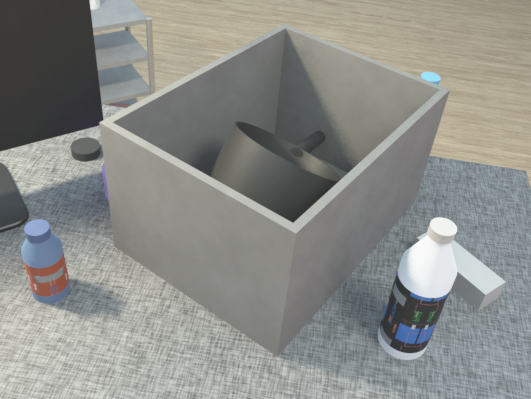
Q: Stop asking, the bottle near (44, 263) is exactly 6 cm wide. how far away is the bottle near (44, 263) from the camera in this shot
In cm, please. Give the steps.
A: Physical size ~ 6.0 cm (your figure)
Edge pixels: (25, 265), (64, 256)
Size in pixels = sqrt((64 - 25)**2 + (265 - 256)**2) = 40 px
Focal length ~ 610 px
Depth = focal length * physical size / size in pixels = 610 * 6.0 / 40 = 91.5 cm
